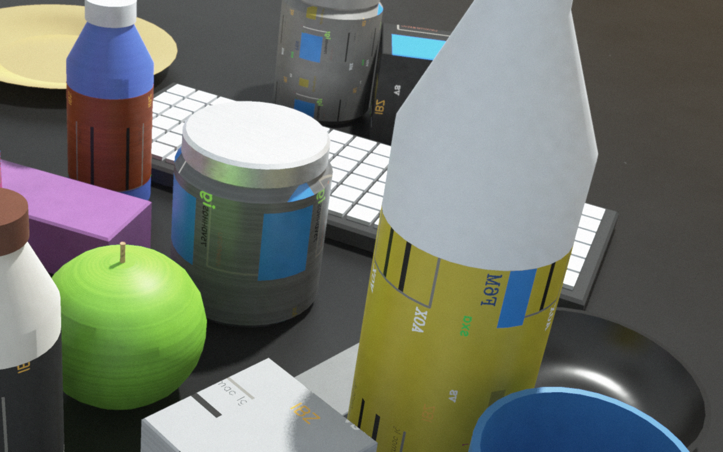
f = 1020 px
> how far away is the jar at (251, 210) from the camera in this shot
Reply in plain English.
The camera depth at the jar at (251, 210) is 52 cm.
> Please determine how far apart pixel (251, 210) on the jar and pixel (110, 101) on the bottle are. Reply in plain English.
The straight-line distance between pixel (251, 210) on the jar and pixel (110, 101) on the bottle is 14.7 cm.
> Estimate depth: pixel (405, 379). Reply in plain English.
Seen from the camera, pixel (405, 379) lies at a depth of 39.8 cm.
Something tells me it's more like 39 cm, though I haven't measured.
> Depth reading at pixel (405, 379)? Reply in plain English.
The range from the camera to pixel (405, 379) is 39.8 cm.
